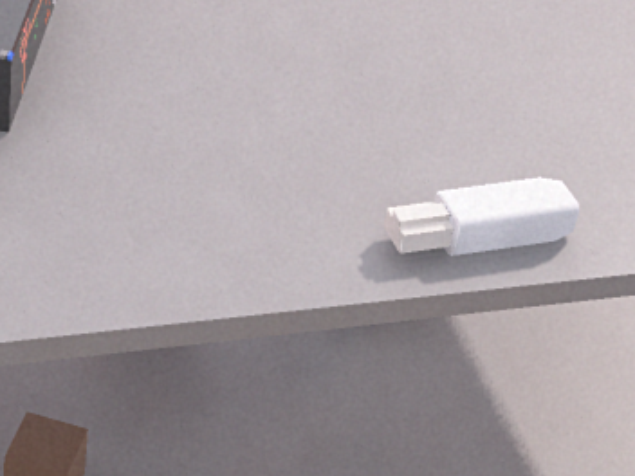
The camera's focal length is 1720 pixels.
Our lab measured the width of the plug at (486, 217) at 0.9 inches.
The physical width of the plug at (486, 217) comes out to 0.9 inches.
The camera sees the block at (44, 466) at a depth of 27.6 inches.
